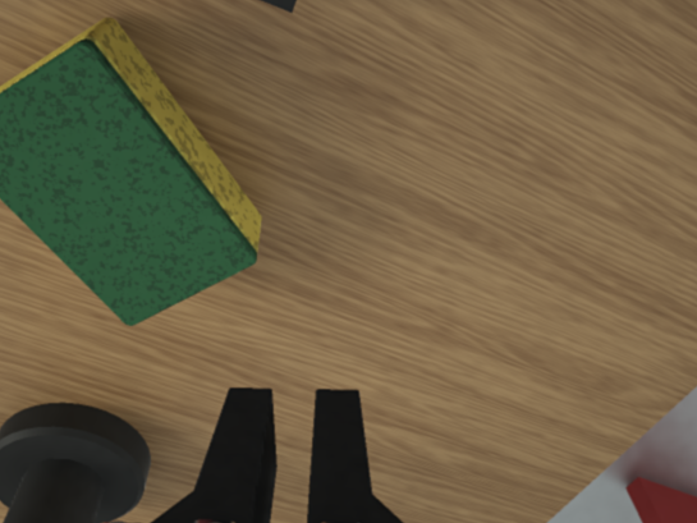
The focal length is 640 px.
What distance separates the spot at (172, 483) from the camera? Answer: 16.1 inches.
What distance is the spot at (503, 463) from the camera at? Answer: 16.3 inches.
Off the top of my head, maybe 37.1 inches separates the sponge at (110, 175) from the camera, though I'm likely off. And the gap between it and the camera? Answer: 9.6 inches.
